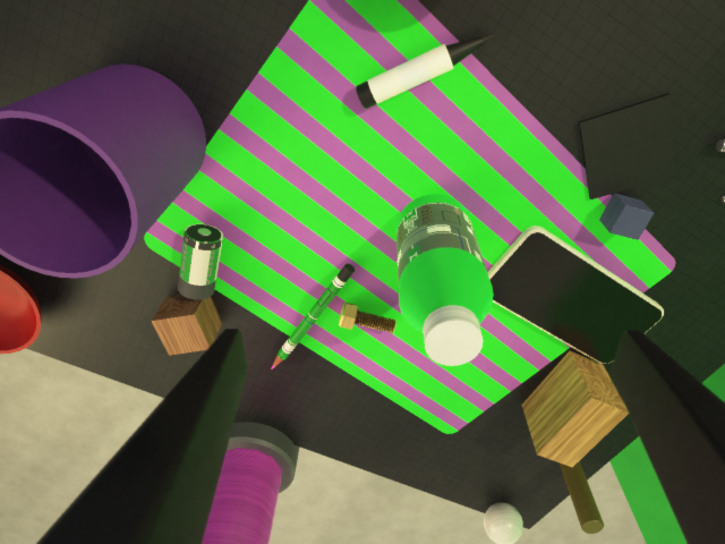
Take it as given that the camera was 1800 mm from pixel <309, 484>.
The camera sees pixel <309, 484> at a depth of 1800 mm.
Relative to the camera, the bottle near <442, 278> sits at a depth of 277 mm.
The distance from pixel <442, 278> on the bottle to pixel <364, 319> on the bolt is 137 mm.
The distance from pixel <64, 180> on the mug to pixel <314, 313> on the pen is 187 mm.
